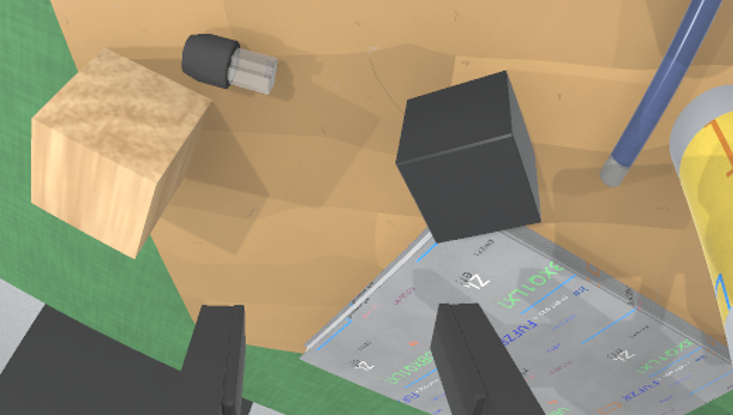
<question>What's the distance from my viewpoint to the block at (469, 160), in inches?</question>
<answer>6.2</answer>
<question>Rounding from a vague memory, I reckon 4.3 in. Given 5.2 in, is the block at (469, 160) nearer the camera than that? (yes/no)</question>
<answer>No.</answer>
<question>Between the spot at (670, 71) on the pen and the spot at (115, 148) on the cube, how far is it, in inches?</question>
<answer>7.3</answer>
